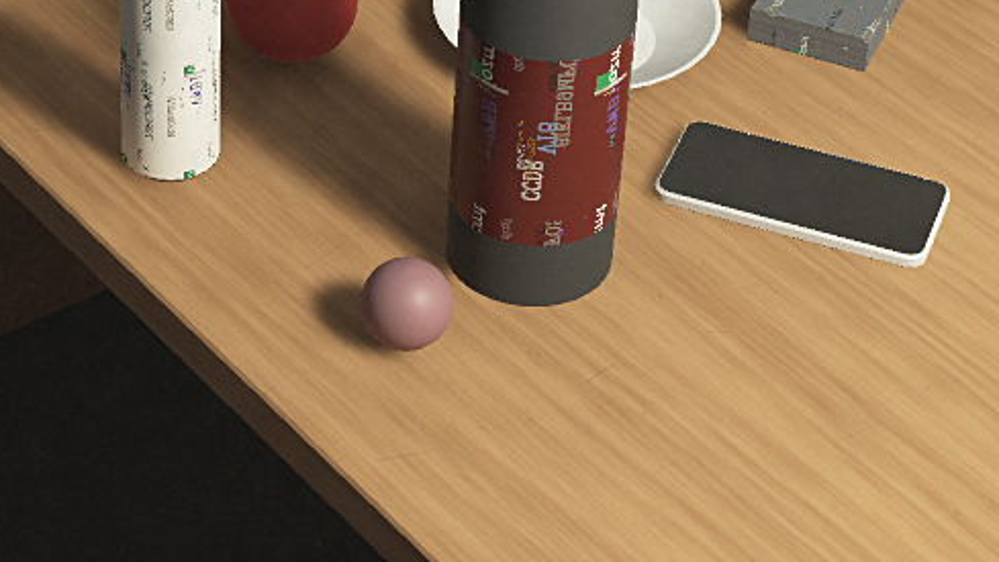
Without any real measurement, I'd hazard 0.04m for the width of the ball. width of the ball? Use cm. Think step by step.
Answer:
Distance from the camera ≈ 152.2 cm
Edge pixels: (360, 304), (452, 304)
Size in pixels = 452 − 360 = 92 px
Focal length ≈ 3060 px
Actual size = distance from the camera × size in pixels / focal length = 152.2 × 92 / 3060 = 4.6 cm
